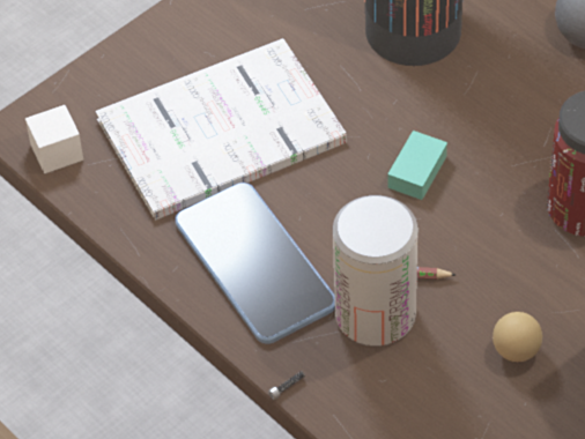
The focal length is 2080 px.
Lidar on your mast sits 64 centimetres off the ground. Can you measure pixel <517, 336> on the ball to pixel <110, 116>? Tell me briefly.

Somewhere around 43 centimetres.

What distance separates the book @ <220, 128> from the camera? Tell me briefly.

Close to 182 centimetres.

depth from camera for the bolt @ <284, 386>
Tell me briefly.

166 centimetres from the camera.

